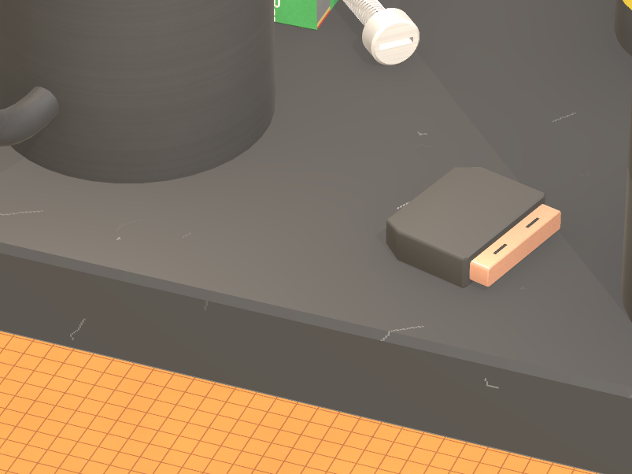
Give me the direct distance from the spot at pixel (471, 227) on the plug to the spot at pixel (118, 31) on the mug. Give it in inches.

Around 4 inches.

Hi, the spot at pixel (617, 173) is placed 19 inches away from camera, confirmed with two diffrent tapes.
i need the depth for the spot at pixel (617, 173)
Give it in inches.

19 inches.

